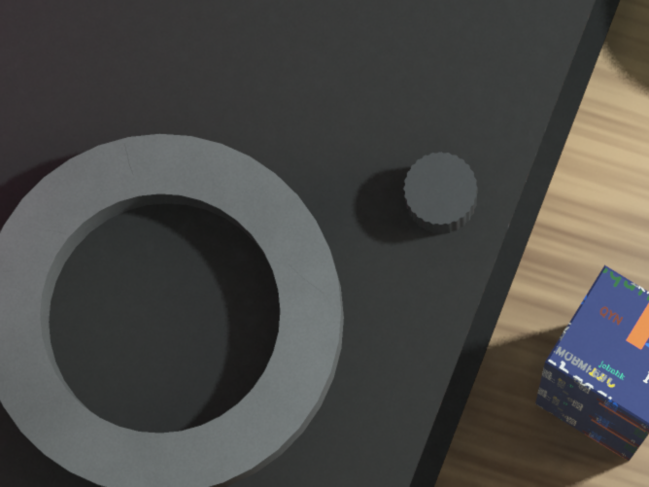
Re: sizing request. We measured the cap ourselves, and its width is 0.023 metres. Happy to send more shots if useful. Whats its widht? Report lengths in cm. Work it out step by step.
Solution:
Actual size = 2.3 cm (as stated)
There's nothing to calculate: the width is 2.3 cm.
